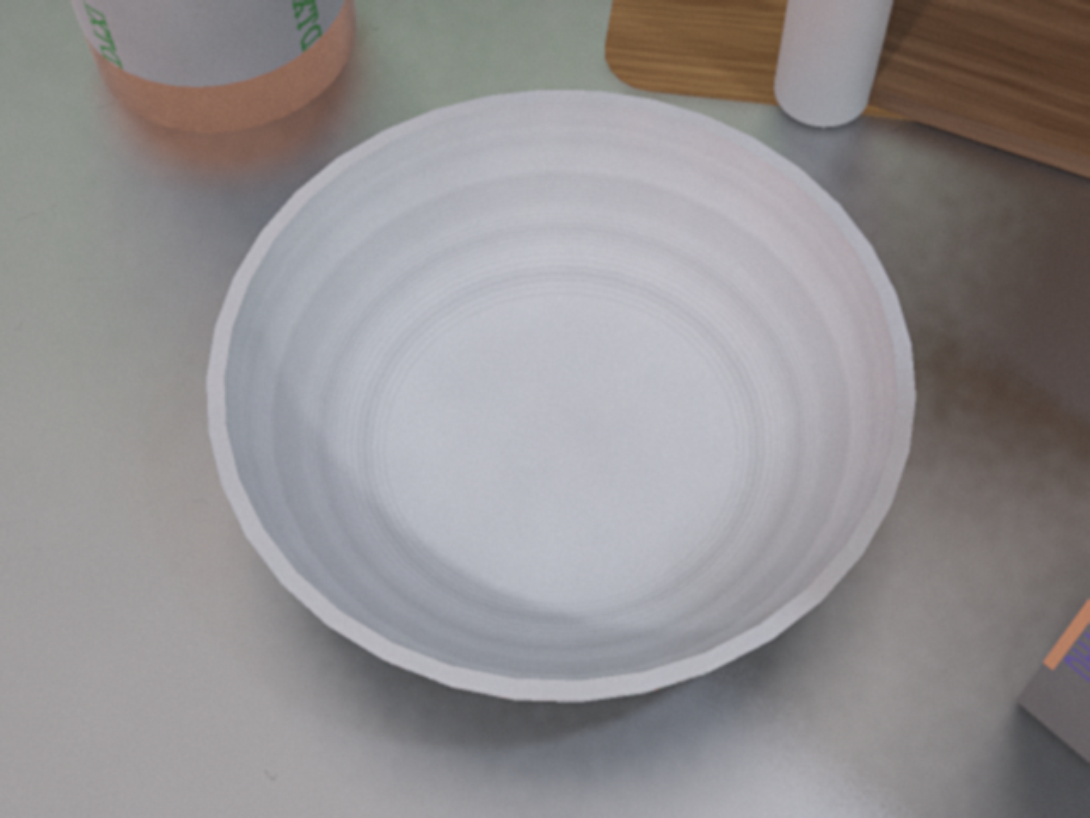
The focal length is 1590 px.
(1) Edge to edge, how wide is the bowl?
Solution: 0.122m.
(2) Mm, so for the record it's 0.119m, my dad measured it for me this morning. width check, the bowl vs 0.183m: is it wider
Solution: No.
